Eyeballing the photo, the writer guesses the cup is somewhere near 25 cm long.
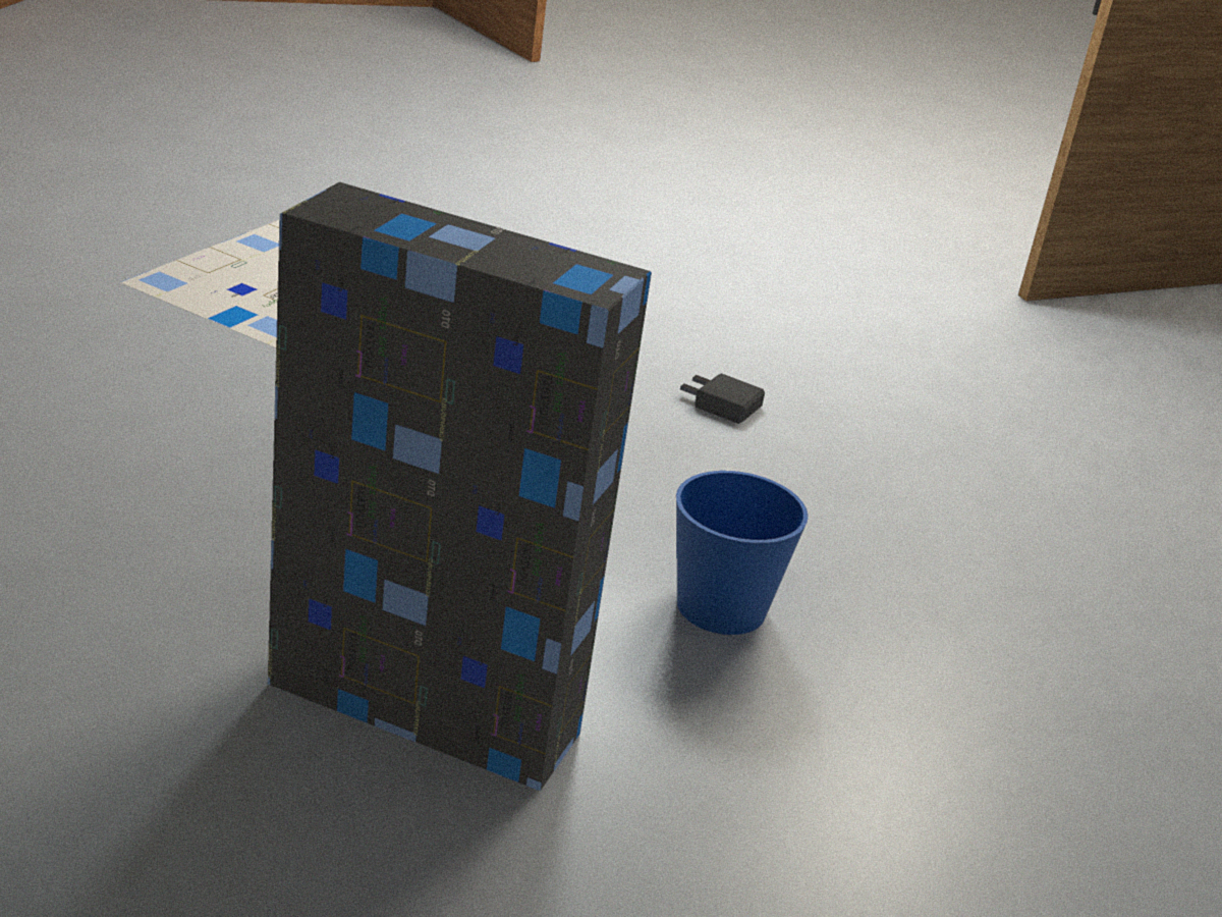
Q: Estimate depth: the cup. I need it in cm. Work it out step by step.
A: Actual size ≈ 11.0 cm
Opposite edges: (742, 472), (742, 633)
Apparent size = 633 - 472 = 161 px
Focal length ≈ 1570 px
Depth = focal length × actual size / apparent size = 1570 × 11.0 / 161 = 107.3 cm
